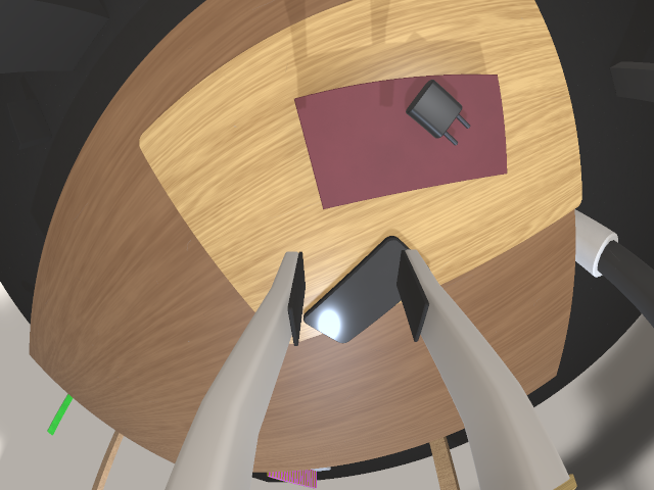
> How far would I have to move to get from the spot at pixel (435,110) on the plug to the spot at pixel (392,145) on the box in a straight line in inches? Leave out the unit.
1.8
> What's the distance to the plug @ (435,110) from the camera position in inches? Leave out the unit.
6.3
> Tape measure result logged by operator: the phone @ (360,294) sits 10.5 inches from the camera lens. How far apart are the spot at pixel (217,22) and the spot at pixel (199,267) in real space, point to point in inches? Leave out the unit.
10
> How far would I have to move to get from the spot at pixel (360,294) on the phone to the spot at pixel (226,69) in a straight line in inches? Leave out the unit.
10
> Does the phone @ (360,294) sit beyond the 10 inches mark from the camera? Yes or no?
Yes.
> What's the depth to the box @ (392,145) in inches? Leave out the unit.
6.9
